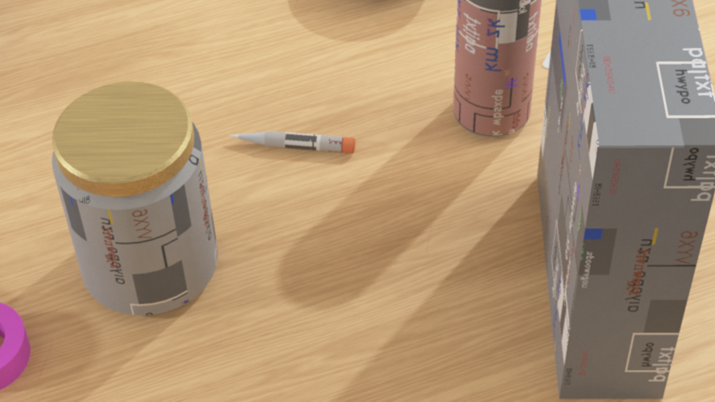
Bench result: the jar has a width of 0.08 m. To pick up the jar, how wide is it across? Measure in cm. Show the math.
True span ≈ 8.0 cm (from the question)
So the width is 8.0 cm.
